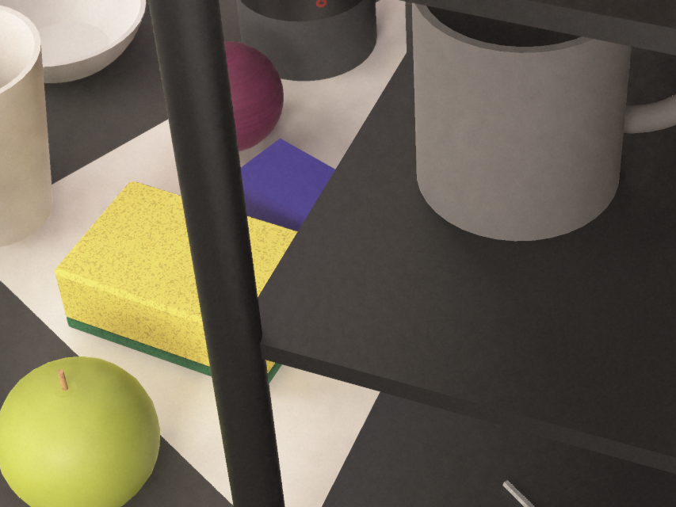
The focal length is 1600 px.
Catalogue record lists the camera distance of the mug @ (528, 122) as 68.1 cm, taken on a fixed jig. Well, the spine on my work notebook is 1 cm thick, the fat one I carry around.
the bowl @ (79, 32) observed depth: 121.8 cm
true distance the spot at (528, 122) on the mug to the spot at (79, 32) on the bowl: 61.4 cm
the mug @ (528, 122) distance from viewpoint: 68.1 cm
